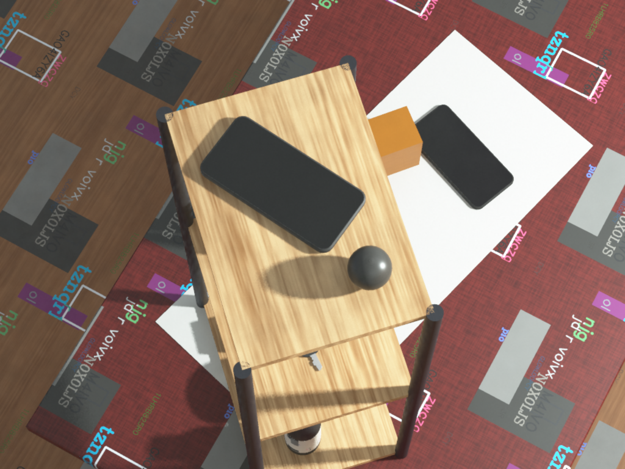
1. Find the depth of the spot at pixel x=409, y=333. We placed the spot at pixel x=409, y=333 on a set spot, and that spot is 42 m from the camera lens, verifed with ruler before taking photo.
I think there's been a mix-up: it looks like 2.24 m, not 42 m.
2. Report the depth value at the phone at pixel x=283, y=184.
1.63 m, roughly.
